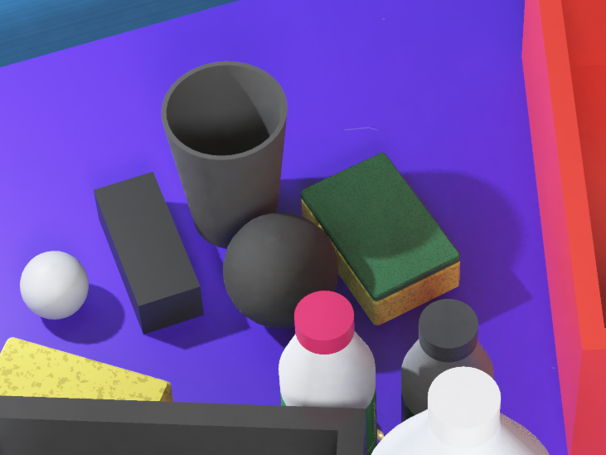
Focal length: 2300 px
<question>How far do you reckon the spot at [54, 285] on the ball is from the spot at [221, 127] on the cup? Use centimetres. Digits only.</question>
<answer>13.9</answer>
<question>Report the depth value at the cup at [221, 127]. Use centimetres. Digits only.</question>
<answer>136.6</answer>
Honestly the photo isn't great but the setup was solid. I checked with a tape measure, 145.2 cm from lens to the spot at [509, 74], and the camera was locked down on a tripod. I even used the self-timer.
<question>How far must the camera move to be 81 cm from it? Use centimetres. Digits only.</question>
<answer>64.2</answer>
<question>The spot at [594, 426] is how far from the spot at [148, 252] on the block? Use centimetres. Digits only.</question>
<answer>28.3</answer>
